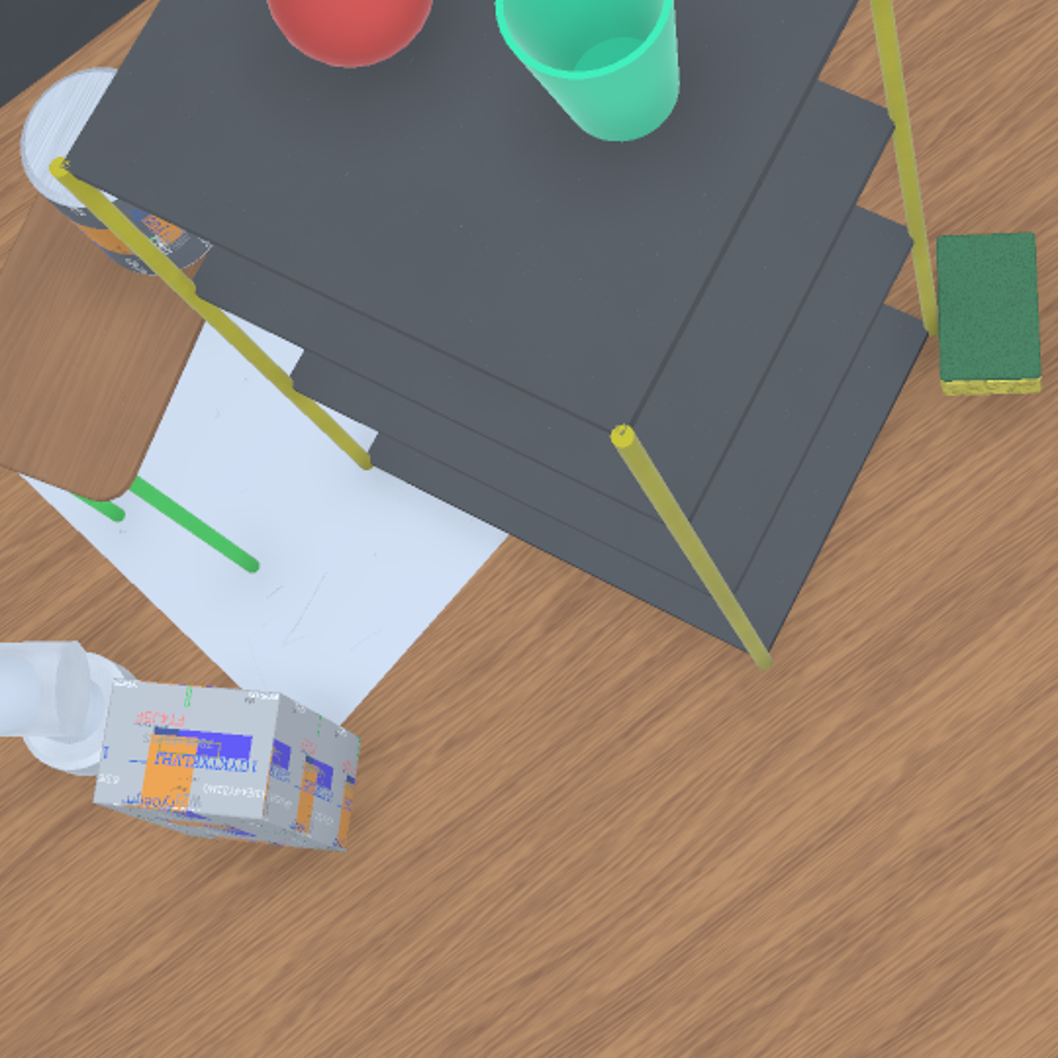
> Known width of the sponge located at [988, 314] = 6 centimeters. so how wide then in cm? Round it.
6 centimeters wide.
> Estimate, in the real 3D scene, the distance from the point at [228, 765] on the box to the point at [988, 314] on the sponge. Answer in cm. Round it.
I get 54 centimeters.
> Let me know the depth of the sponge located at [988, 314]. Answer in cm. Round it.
Depth: 152 centimeters.
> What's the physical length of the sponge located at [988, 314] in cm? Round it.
10 centimeters.
